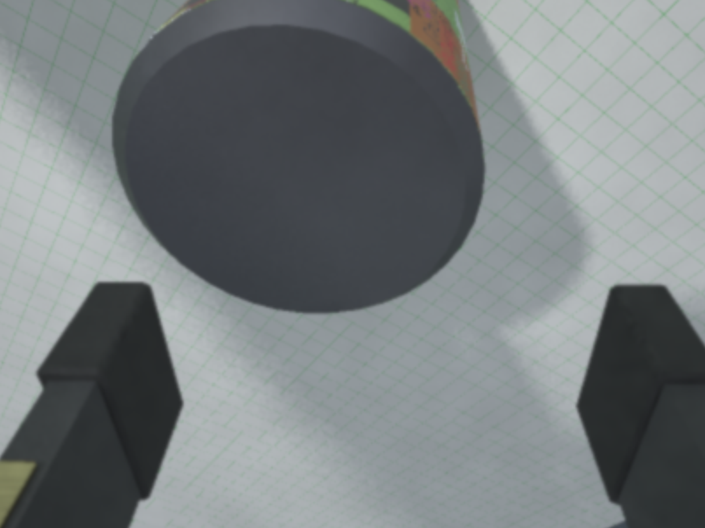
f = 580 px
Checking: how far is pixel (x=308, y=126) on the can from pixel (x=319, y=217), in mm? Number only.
20
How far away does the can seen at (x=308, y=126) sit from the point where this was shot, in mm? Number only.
104
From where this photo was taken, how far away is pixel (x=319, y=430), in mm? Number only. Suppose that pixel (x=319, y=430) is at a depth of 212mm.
212
